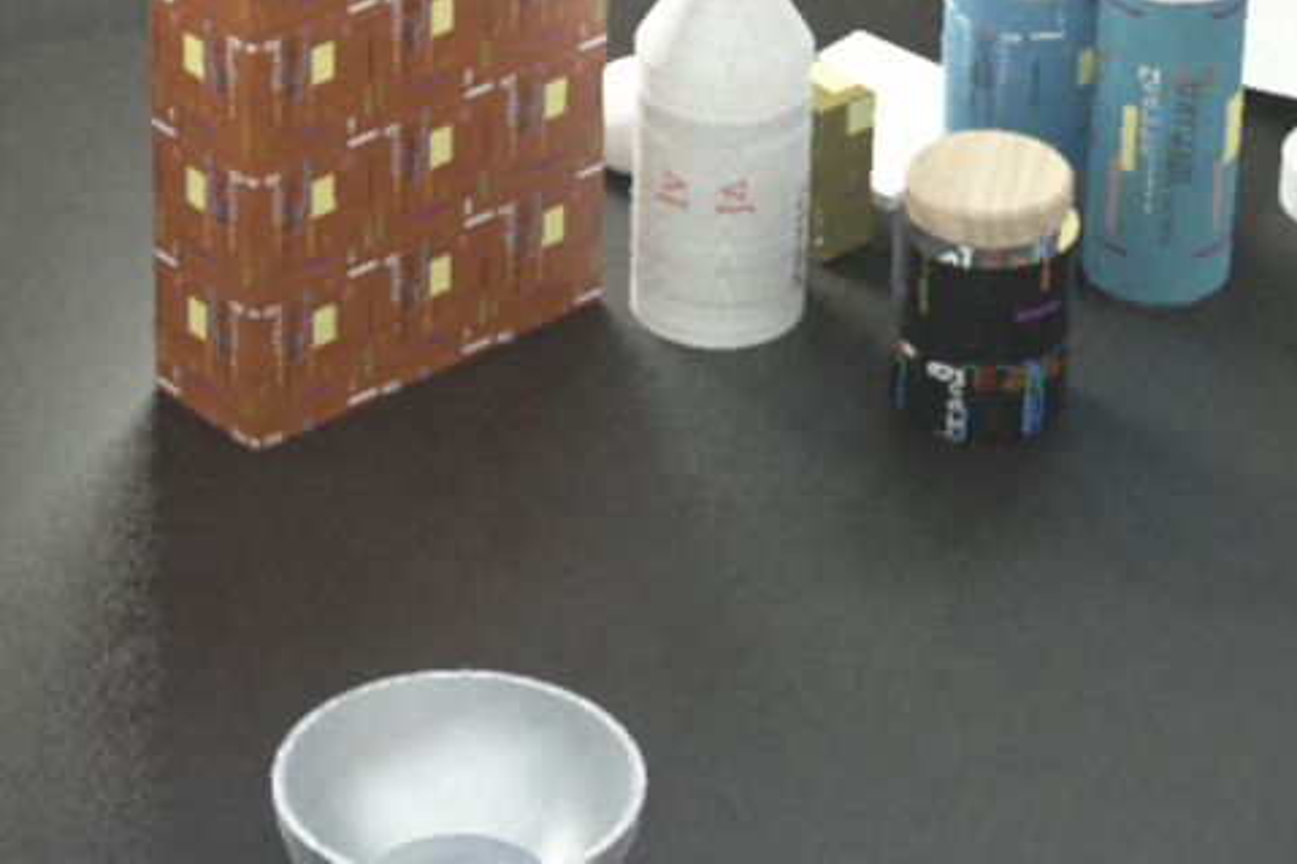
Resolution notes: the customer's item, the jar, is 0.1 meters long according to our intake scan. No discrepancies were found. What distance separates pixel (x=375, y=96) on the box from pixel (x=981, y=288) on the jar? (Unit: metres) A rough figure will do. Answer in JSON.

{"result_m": 0.2}

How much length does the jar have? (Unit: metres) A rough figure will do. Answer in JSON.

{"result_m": 0.1}

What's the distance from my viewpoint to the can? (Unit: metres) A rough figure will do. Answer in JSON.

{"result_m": 2.2}

